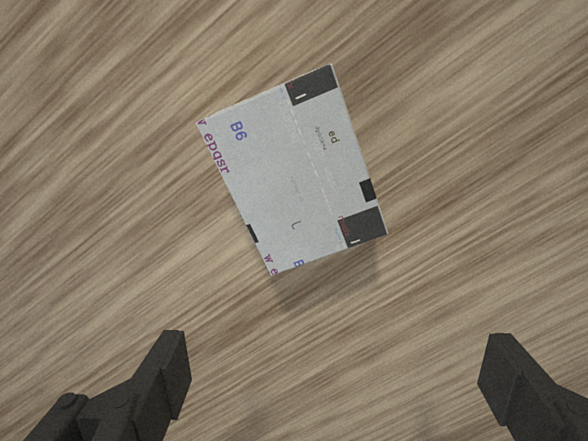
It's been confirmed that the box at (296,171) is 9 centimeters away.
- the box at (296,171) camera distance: 9 centimeters
